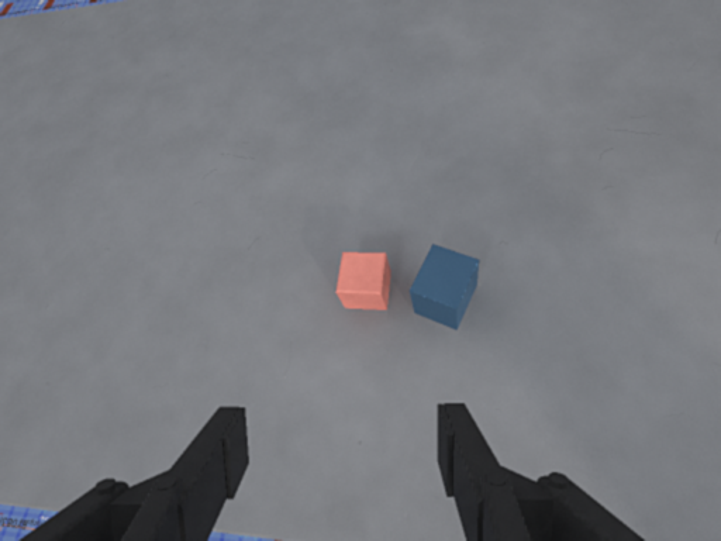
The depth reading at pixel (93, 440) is 38.1 cm.
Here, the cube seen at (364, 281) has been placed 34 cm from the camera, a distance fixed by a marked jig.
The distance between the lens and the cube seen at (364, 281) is 34 cm.
